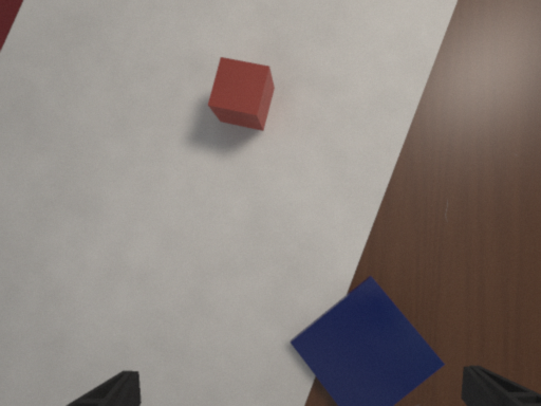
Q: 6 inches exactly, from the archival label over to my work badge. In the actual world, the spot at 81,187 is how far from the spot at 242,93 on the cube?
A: 5.1 inches.
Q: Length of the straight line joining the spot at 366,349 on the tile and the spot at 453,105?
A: 6.2 inches.
